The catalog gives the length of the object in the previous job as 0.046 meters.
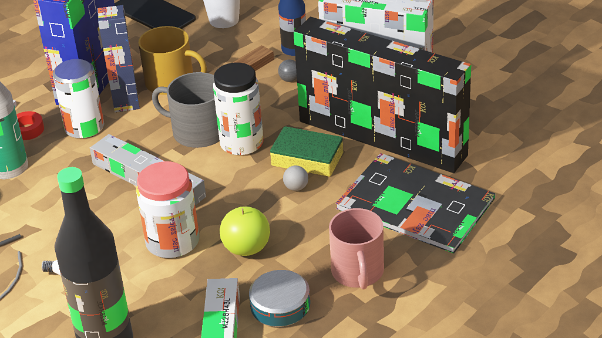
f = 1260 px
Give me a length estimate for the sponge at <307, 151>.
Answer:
The overall length of the sponge at <307, 151> works out to 0.11 meters.
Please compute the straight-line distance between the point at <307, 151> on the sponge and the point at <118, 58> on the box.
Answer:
The 3D distance between the point at <307, 151> on the sponge and the point at <118, 58> on the box comes to 0.36 meters.
